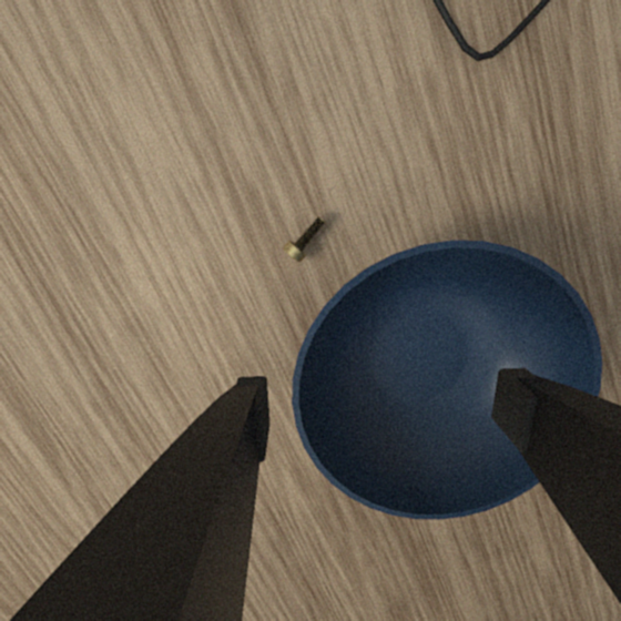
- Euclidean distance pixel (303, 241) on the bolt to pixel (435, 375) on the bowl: 10.2cm
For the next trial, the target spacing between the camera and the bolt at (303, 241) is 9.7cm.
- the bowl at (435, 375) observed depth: 20.1cm
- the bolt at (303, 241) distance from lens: 17.6cm
